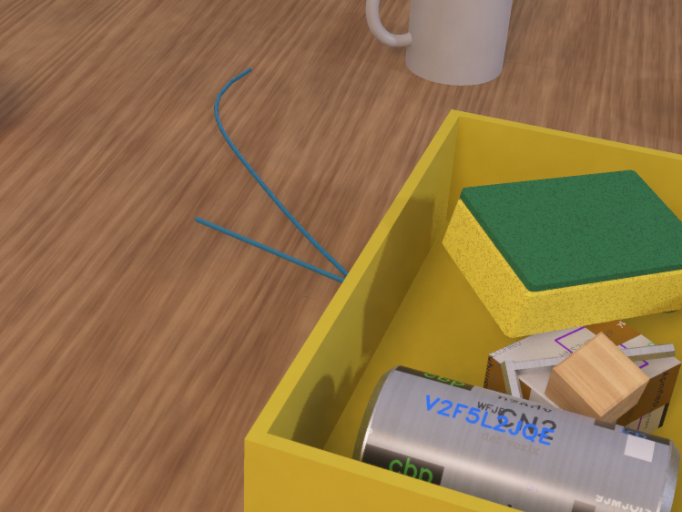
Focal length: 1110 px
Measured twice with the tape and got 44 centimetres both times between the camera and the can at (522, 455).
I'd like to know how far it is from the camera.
The distance between the lens and the can at (522, 455) is 44 centimetres.
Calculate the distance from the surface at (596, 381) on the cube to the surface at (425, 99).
The surface at (596, 381) on the cube and the surface at (425, 99) are 40.8 centimetres apart.
